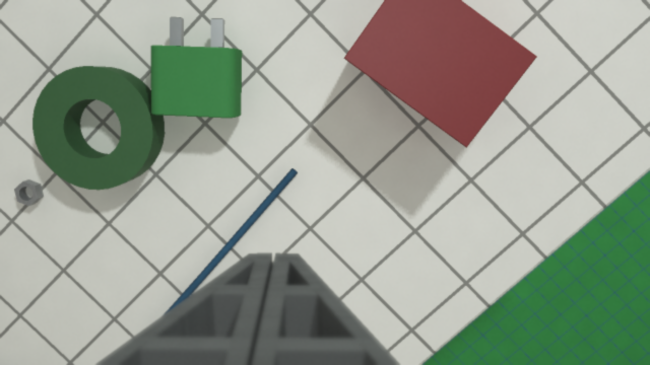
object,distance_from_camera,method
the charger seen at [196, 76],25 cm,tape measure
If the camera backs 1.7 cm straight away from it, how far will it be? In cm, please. Going by the figure you gave, it's 26.7 cm.
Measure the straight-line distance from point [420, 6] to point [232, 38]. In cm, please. 9 cm
